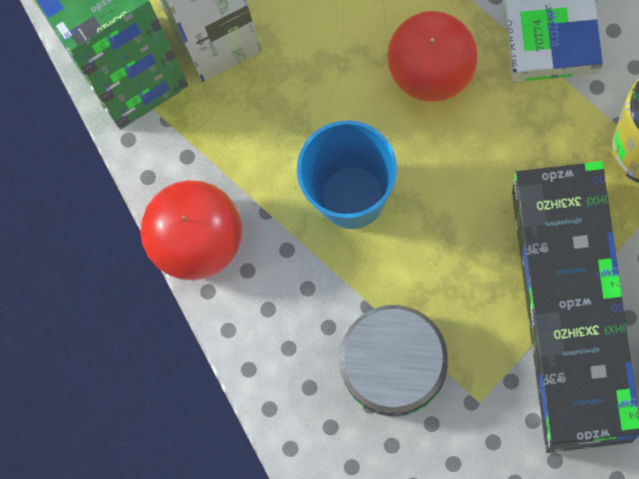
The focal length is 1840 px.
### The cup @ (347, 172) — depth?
149 cm

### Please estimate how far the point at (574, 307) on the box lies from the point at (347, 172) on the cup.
23 cm

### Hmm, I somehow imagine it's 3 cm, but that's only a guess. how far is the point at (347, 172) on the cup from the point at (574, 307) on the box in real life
23 cm

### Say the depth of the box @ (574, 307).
139 cm

